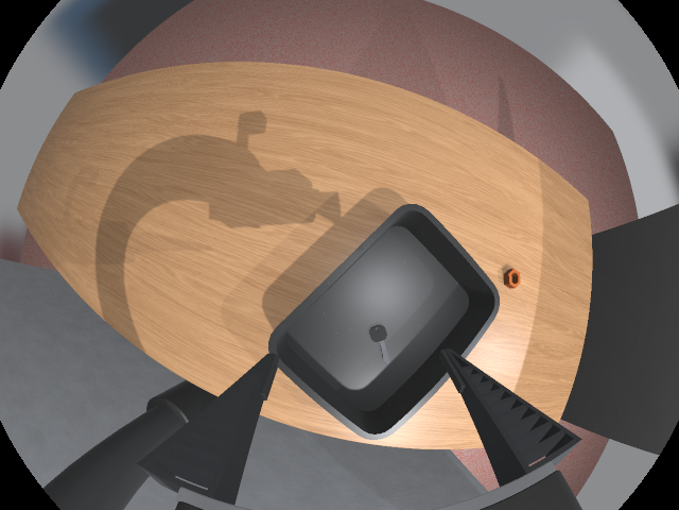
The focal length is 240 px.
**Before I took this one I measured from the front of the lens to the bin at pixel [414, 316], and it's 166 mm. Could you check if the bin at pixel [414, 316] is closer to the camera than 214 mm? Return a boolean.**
true

